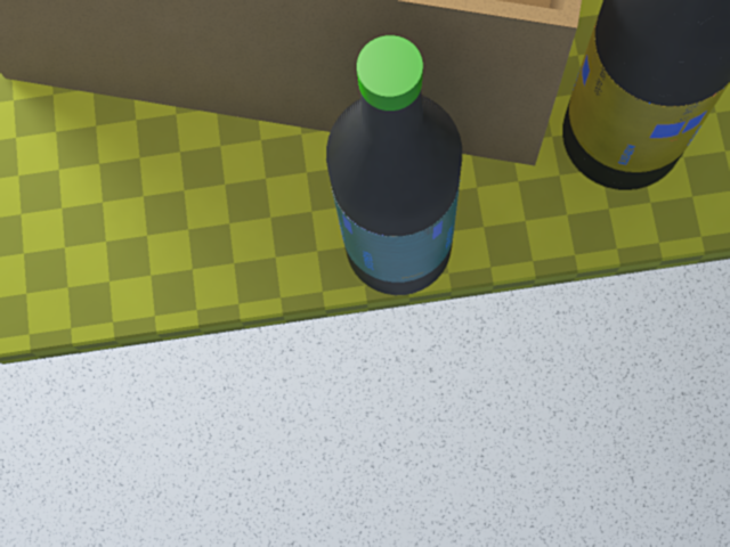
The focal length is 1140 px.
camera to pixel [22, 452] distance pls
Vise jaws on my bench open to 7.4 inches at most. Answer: The camera is separated from pixel [22, 452] by 68.1 inches.
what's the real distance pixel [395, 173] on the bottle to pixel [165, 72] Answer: The segment joining pixel [395, 173] on the bottle and pixel [165, 72] has a length of 10.1 inches.
